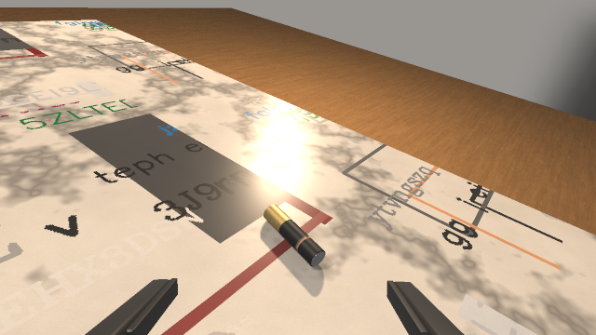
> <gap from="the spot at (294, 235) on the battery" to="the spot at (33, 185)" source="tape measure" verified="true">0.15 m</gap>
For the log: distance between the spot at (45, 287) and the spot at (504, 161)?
2.654 m
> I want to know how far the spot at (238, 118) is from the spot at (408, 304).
0.25 m
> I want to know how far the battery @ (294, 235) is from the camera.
0.193 m
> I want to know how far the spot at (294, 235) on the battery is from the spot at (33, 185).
0.15 m
